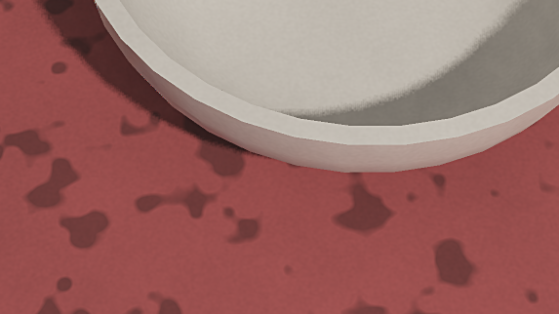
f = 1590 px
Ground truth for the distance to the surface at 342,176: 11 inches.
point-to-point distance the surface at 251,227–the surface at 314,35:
1.6 inches.
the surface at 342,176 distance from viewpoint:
11 inches.
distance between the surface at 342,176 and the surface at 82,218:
1.8 inches.
